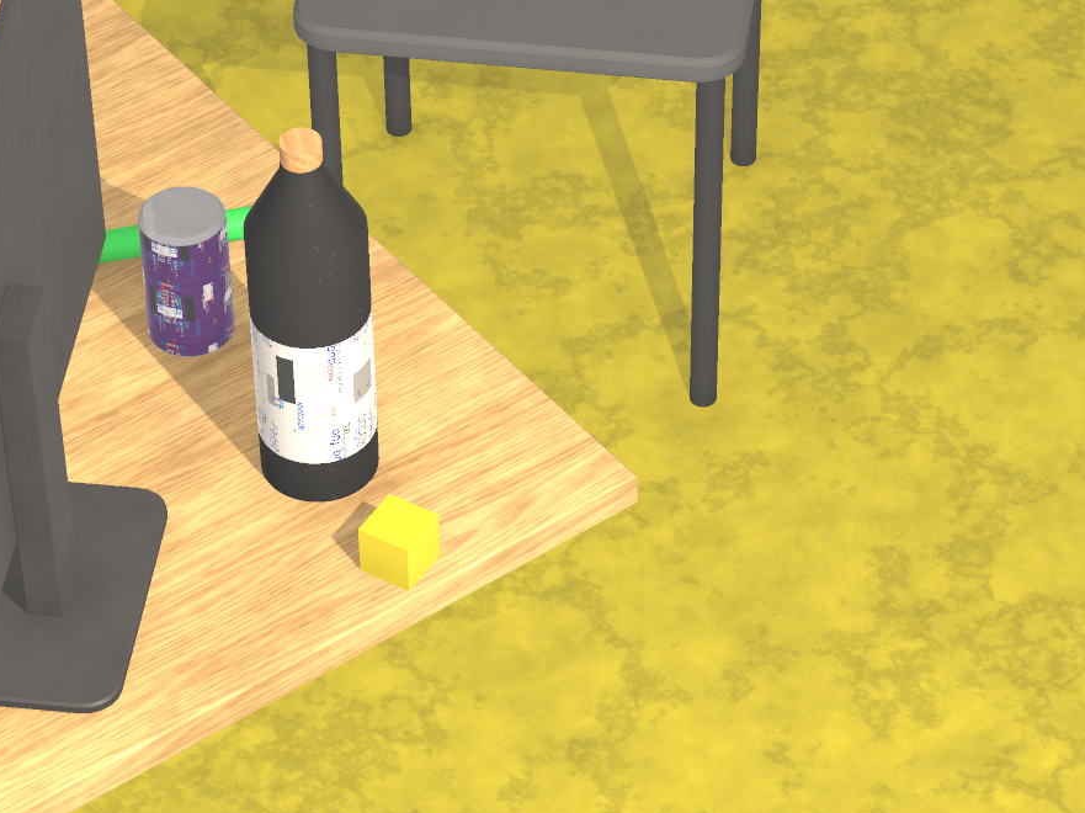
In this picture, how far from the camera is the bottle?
10.2 ft

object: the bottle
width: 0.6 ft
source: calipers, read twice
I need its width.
0.6 ft

